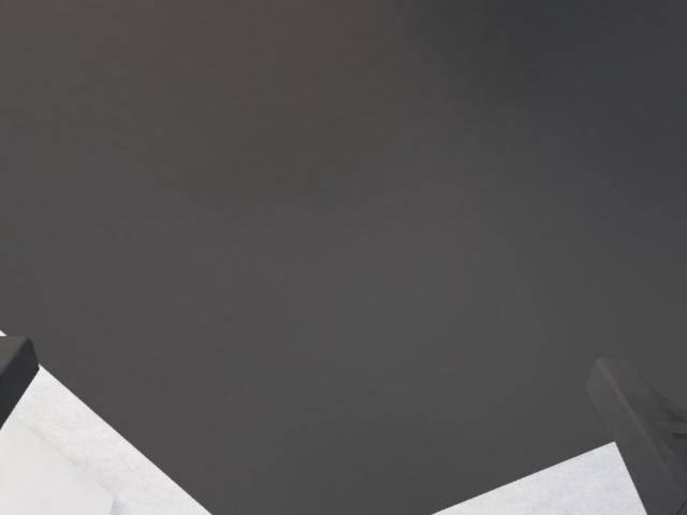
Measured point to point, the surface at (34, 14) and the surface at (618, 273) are 7.5 inches apart.
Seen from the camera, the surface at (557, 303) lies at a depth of 7.6 inches.
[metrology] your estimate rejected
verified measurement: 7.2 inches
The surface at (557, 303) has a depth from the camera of 7.2 inches.
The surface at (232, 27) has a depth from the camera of 5.2 inches.
